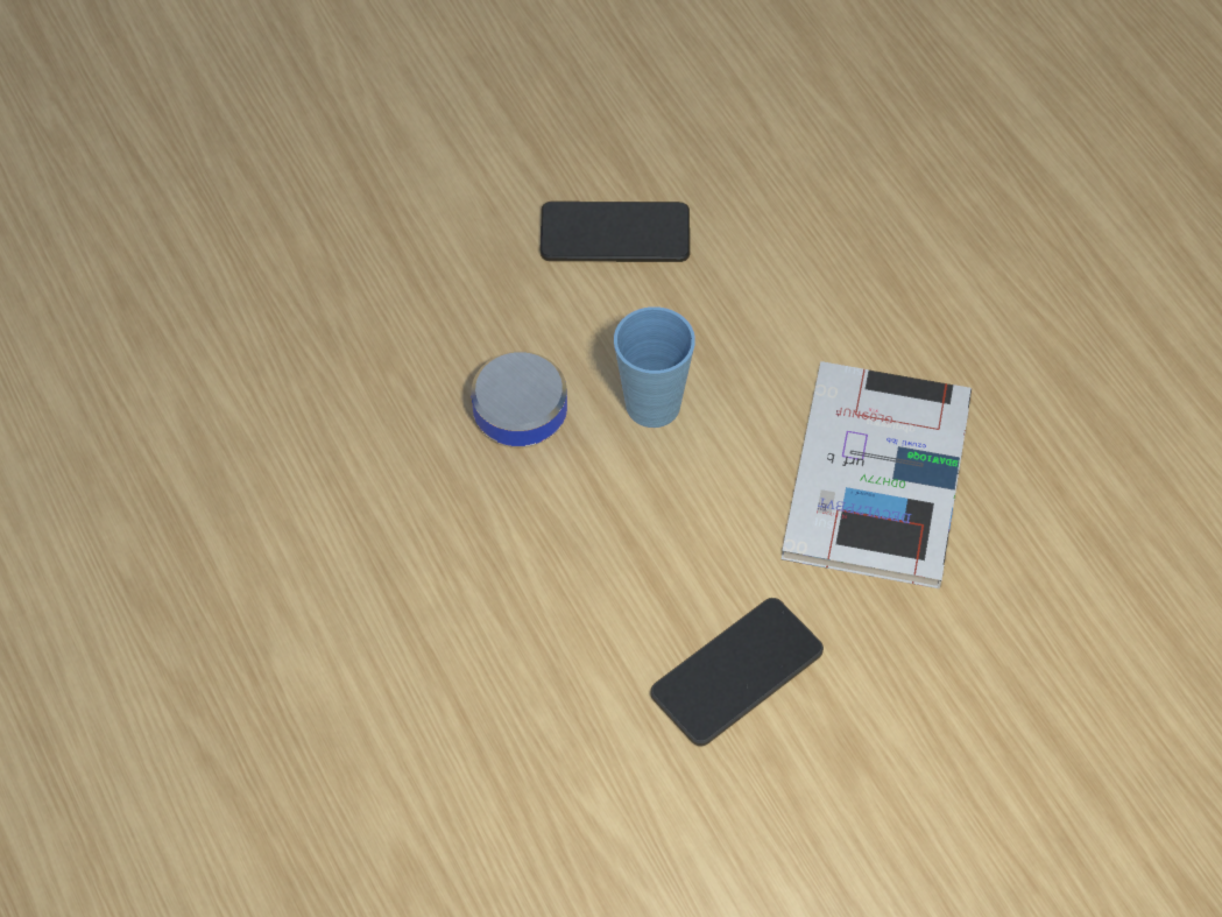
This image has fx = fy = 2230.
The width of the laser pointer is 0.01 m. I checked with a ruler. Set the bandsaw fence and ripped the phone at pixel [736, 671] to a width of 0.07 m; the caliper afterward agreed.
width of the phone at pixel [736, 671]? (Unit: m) 0.07
